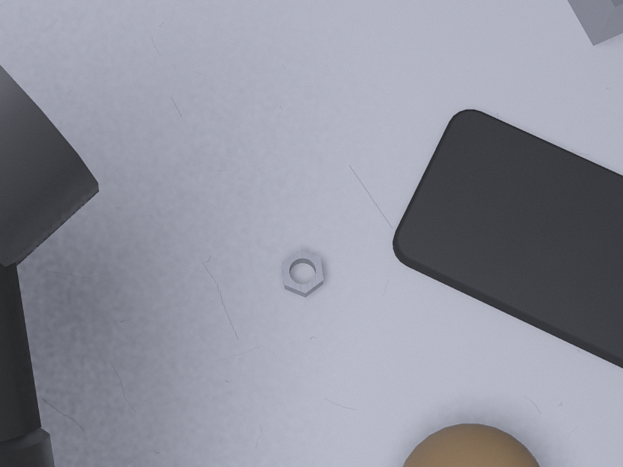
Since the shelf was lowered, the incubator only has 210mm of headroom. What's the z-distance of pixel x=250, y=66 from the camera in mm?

529mm.

